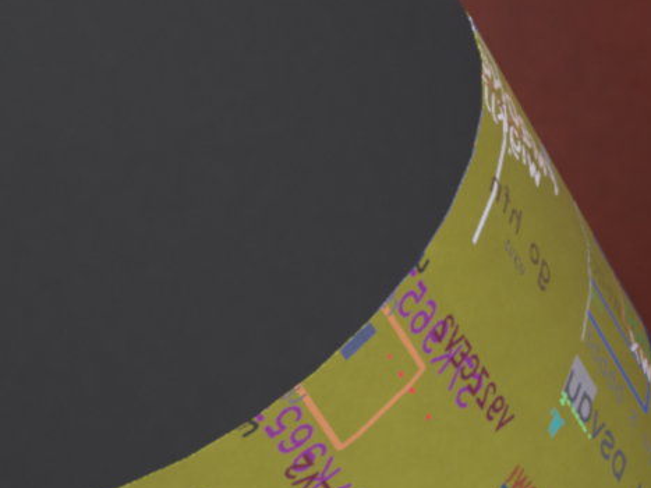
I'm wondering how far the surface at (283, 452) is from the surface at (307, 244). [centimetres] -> 2.3 centimeters.
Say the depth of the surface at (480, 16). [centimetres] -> 38.1 centimeters.
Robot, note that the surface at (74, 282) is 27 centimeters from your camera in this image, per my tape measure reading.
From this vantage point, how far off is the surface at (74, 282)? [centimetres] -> 27 centimeters.
